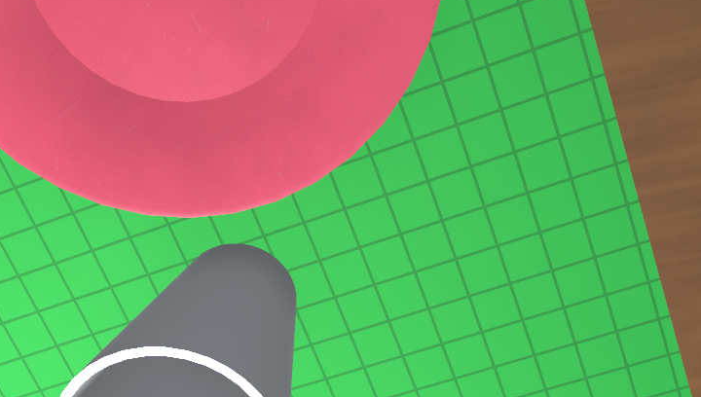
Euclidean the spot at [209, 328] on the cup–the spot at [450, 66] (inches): 5.4
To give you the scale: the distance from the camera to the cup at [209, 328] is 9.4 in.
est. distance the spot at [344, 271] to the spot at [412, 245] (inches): 1.3
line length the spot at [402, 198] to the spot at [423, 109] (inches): 1.5
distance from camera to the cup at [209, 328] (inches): 9.4
